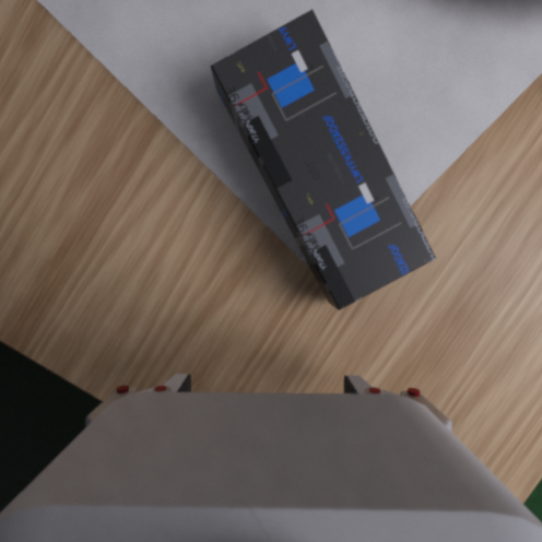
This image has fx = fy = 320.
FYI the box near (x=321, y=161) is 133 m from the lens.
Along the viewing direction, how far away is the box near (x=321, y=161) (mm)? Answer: I think there's been a mix-up: it looks like 133 mm, not 133 m.
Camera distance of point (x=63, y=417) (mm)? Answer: 310 mm
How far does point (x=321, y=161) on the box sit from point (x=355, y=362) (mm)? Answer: 100 mm
